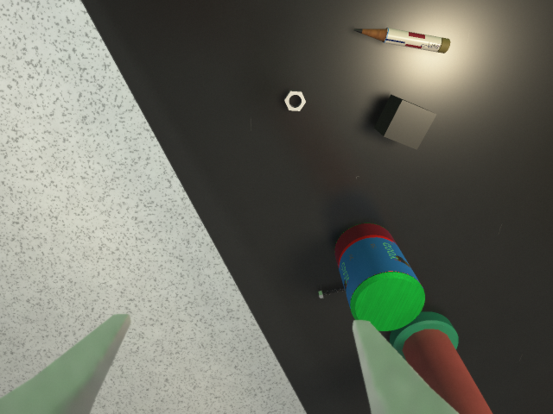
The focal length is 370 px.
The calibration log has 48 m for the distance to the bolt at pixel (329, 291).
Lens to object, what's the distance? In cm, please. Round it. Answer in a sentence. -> That 48 m doesn't fit this picture. I'd estimate 48 centimetres.
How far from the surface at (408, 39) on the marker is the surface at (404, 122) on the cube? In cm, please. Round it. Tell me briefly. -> Approximately 8 centimetres.
